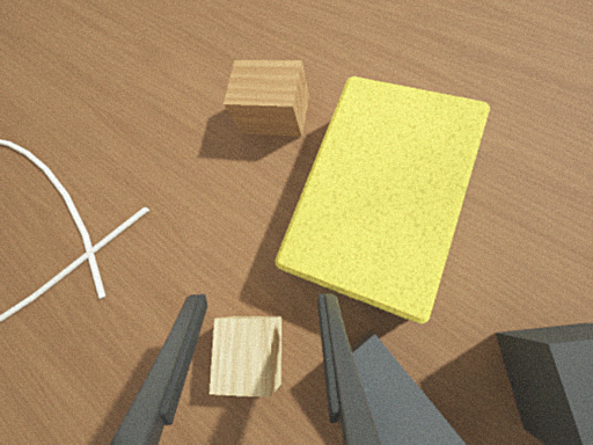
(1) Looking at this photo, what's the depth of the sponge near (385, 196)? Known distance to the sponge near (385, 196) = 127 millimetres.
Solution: 127 millimetres
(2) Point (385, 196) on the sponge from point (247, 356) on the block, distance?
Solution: about 92 millimetres
